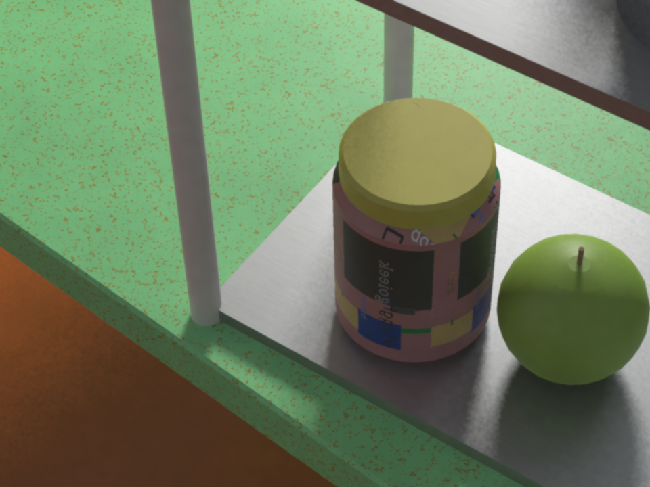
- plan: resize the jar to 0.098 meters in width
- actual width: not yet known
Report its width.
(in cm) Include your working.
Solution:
Depth: about 74.7 cm
Edges: (333, 230), (497, 230)
Span in pixels = 497 - 333 = 164 px
Focal length: about 1710 px
Actual span = depth * span in pixels / focal length = 74.7 * 164 / 1710 = 7.2 cm
